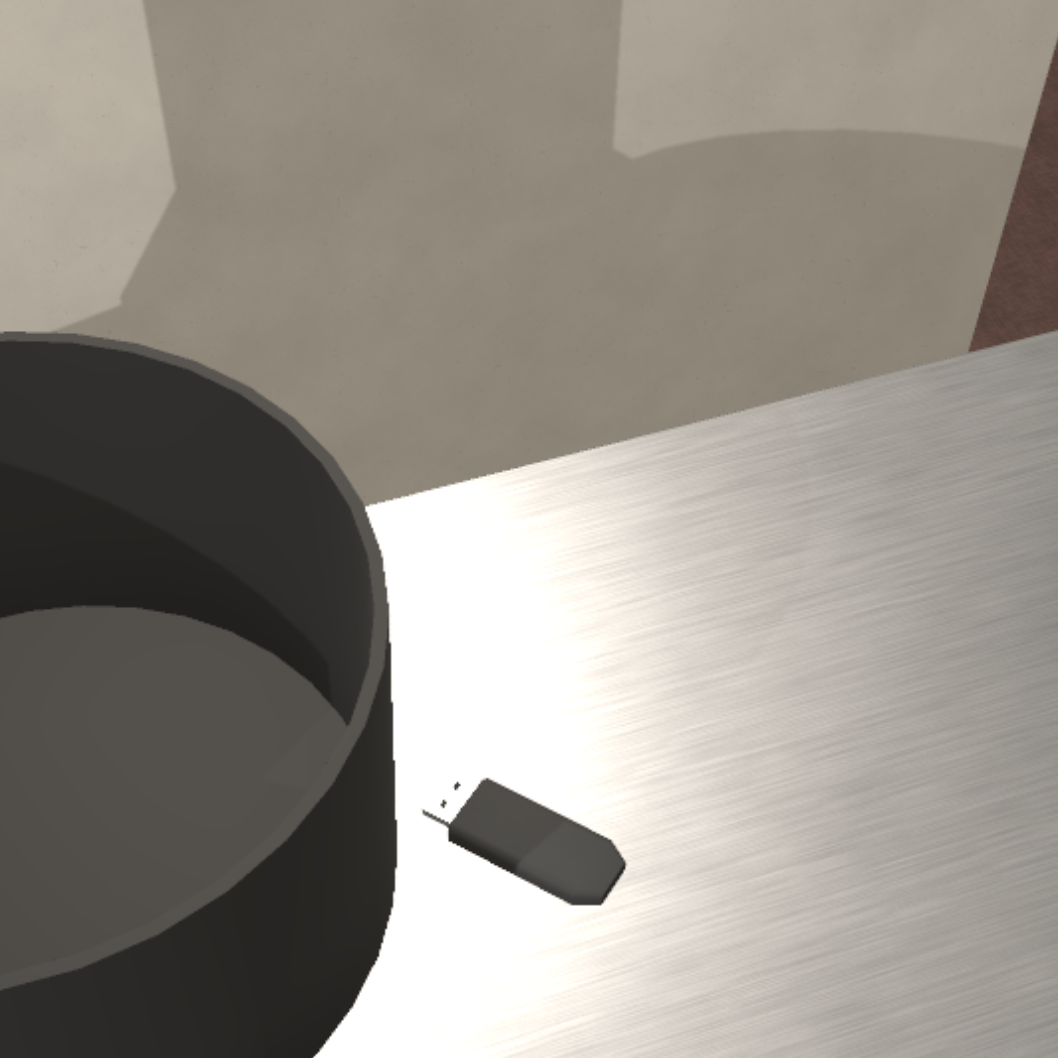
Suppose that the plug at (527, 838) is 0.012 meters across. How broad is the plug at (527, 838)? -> 0.012 meters
